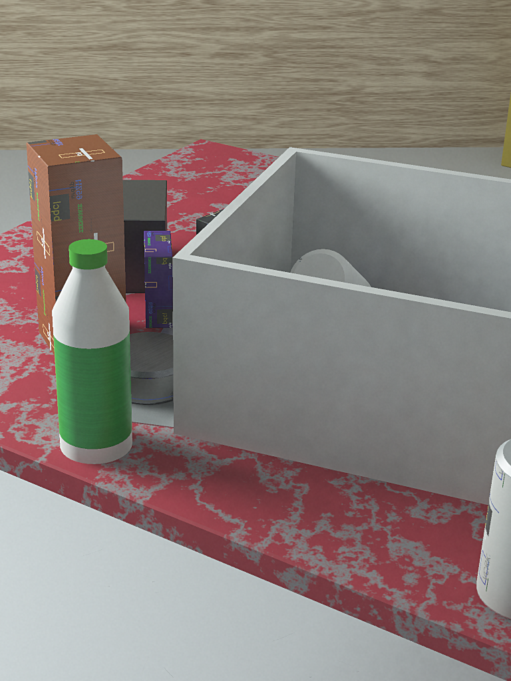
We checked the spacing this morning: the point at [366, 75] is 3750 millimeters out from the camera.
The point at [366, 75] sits 3750 millimeters from the camera.
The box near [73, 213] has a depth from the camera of 1068 millimeters.
